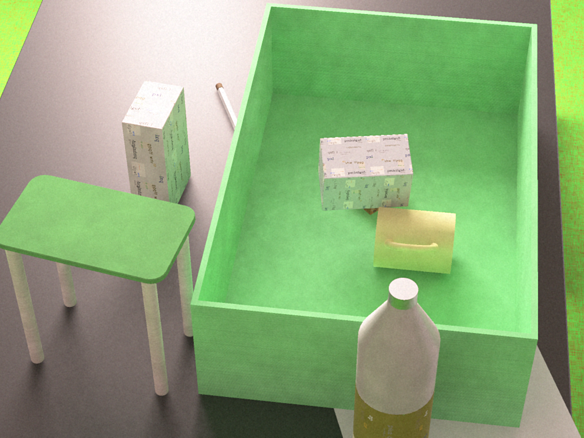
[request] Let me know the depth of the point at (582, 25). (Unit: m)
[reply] 3.67 m
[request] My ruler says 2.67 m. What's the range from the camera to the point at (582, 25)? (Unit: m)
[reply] 2.67 m
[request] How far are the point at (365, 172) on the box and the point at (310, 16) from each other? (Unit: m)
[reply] 0.24 m
